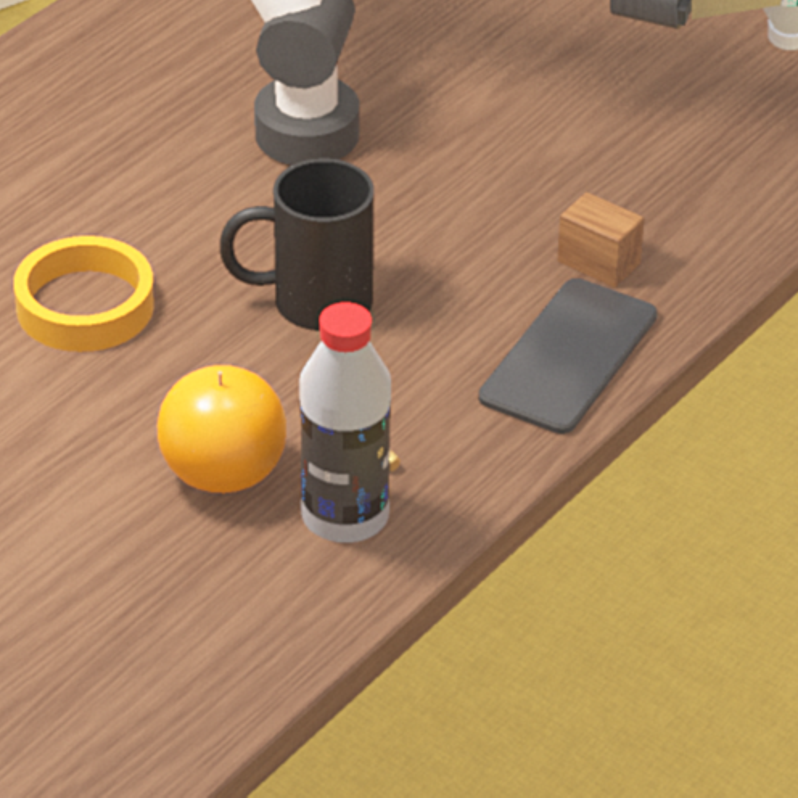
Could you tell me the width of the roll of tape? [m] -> around 0.09 metres
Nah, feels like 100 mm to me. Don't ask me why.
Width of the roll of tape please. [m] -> around 0.09 metres
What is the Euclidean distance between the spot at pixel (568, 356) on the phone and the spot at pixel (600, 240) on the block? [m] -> around 0.1 metres
